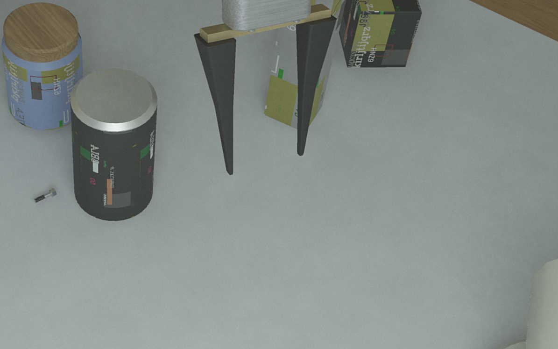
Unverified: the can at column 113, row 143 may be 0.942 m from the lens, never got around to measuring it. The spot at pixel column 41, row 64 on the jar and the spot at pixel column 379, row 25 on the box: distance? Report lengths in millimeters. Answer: 320
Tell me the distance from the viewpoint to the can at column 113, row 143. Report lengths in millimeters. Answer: 789
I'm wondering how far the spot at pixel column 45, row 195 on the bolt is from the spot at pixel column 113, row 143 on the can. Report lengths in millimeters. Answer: 117
